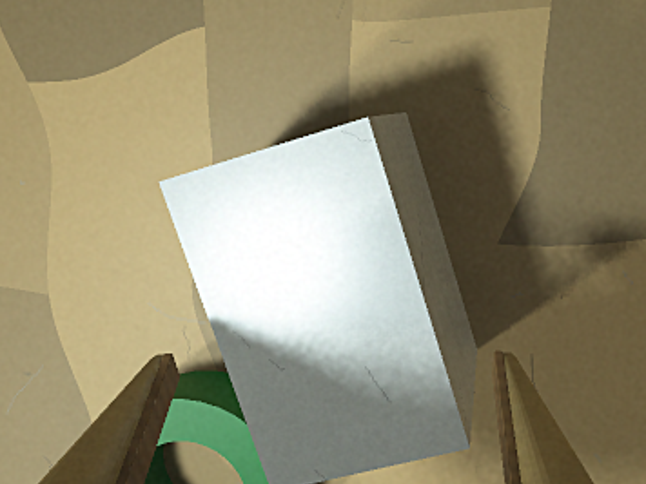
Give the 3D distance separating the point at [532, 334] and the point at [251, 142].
8.9 cm
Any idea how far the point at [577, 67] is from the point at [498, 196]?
3.6 cm
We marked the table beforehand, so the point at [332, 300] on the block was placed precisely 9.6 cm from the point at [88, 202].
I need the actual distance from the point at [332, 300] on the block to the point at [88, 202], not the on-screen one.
9.6 cm
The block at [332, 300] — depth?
12.8 cm
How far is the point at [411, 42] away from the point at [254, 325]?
8 cm
